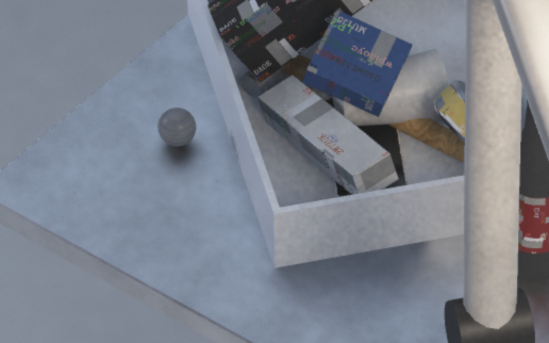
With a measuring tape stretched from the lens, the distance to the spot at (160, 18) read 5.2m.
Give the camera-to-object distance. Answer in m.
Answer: 5.2 m.
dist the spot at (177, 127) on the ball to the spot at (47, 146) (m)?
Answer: It comes to 0.15 m.
